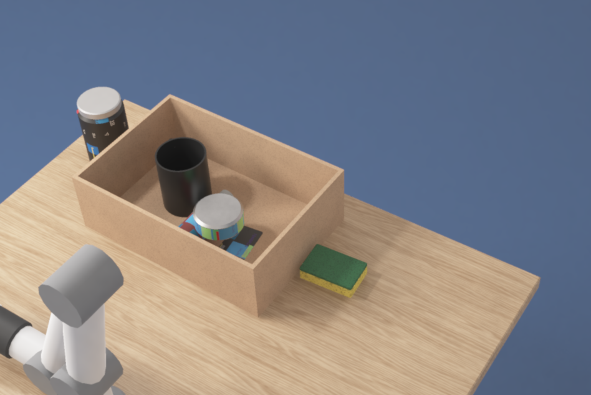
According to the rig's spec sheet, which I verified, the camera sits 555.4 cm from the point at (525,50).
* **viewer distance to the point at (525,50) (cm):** 555.4
